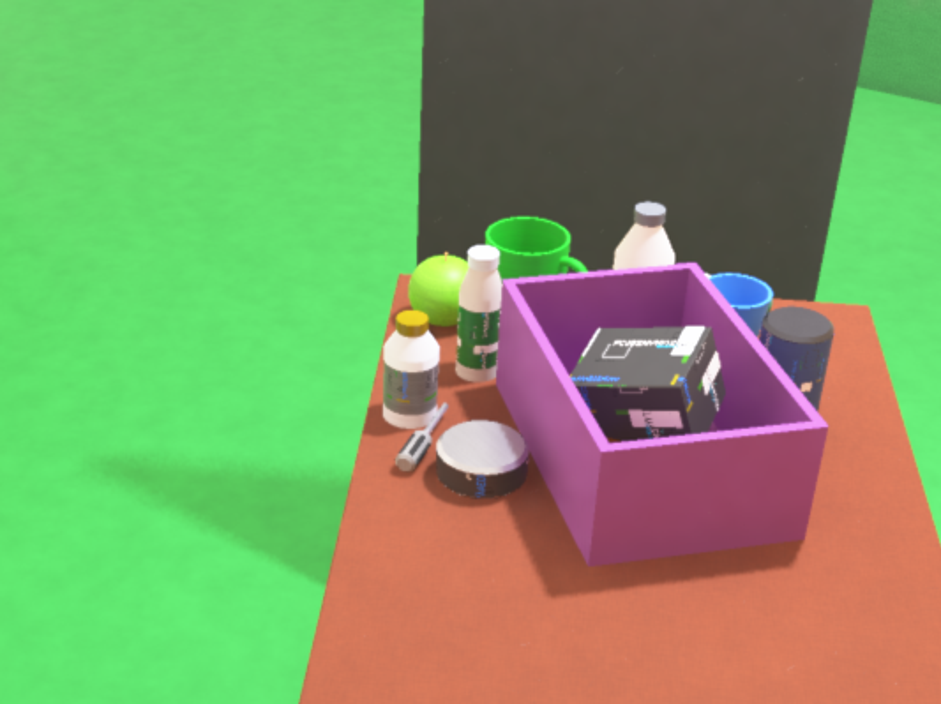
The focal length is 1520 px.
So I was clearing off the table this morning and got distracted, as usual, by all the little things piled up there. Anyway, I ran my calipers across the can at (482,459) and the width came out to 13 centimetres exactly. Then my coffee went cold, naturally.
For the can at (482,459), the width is 13 centimetres.
